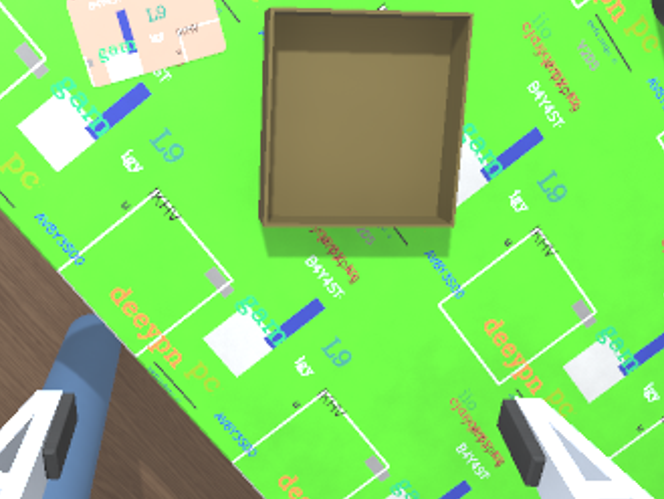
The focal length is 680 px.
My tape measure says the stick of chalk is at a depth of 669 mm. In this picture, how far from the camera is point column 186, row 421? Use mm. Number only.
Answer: 1143
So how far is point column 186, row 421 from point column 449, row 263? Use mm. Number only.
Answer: 789
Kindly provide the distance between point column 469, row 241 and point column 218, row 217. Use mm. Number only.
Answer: 170
